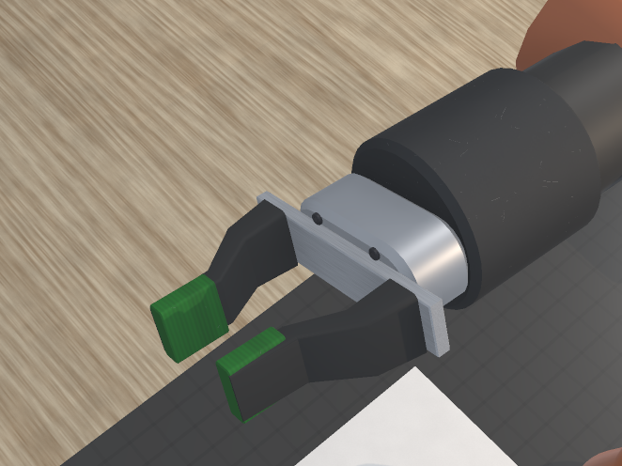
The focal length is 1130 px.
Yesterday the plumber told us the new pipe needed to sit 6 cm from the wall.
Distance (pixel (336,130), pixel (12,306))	56 cm.
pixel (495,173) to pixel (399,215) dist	4 cm.
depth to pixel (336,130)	179 cm.
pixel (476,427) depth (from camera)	77 cm.
